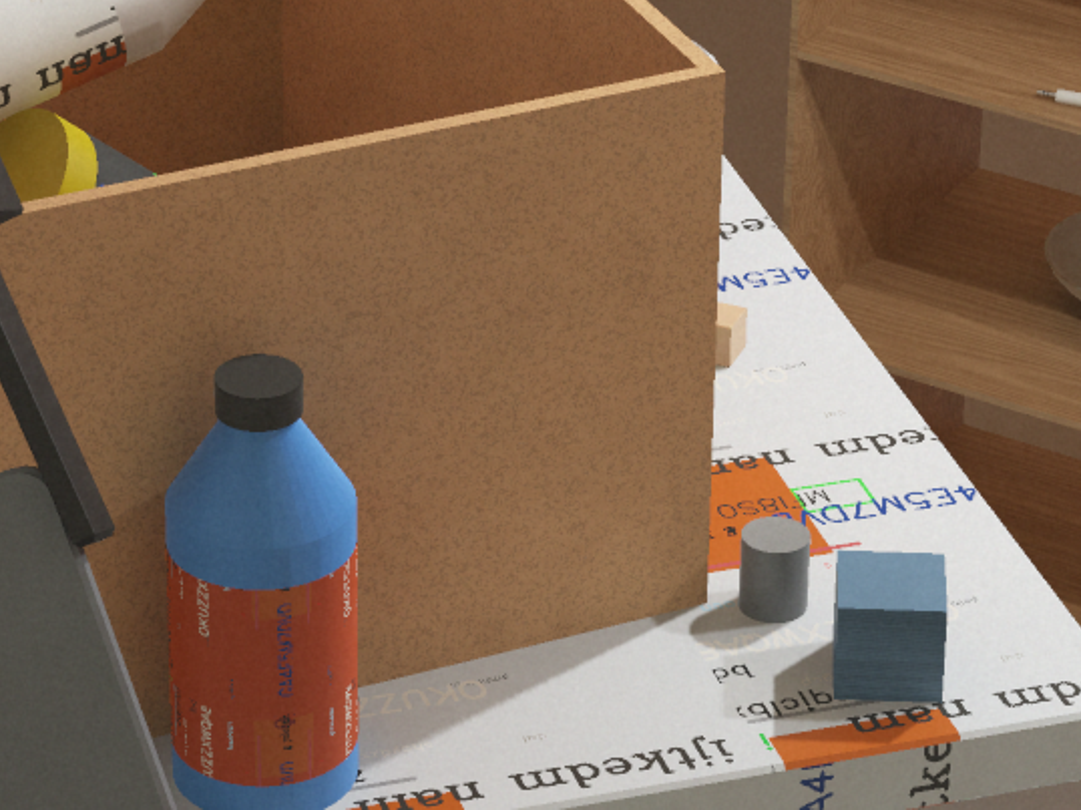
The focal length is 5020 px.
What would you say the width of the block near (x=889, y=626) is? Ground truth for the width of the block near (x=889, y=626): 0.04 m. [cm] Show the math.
Actual size = 4.0 cm (from the question)
No estimate is needed, so the answer is 4.0 cm.
